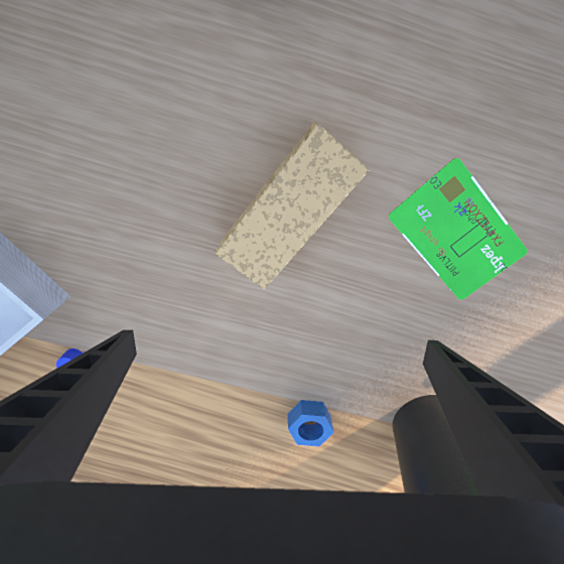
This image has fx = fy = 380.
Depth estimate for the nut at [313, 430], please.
31.3 cm.
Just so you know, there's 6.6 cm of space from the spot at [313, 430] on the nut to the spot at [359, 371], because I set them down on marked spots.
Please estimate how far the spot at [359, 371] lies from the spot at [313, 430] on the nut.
6.6 cm.
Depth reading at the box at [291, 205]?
21.5 cm.
